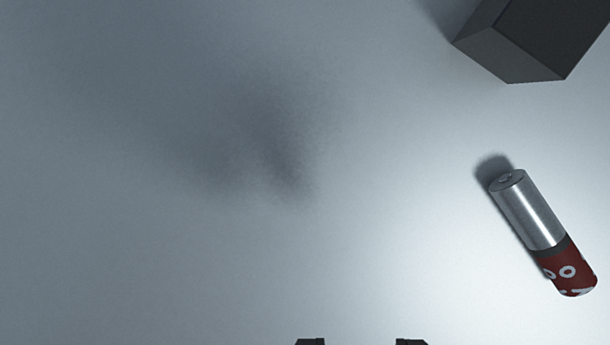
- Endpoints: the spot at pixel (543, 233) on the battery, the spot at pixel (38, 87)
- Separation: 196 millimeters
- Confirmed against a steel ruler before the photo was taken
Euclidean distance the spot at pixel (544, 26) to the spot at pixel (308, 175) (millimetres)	91
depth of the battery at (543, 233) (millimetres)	153
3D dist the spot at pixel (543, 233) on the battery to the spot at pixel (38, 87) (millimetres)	196
